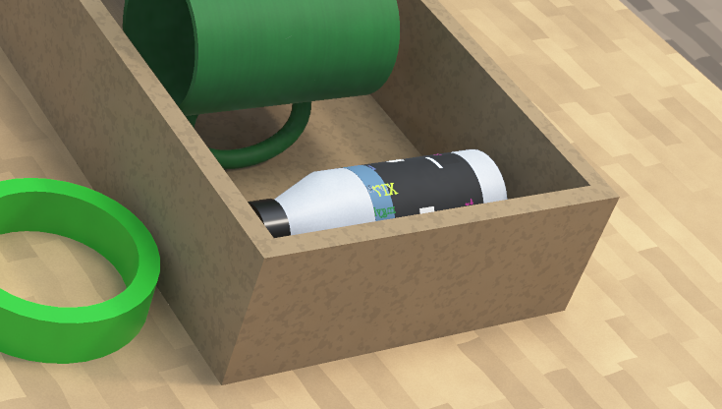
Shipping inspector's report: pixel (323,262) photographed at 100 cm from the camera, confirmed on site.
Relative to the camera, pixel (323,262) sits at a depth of 100 cm.
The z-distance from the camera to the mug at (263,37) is 109 cm.
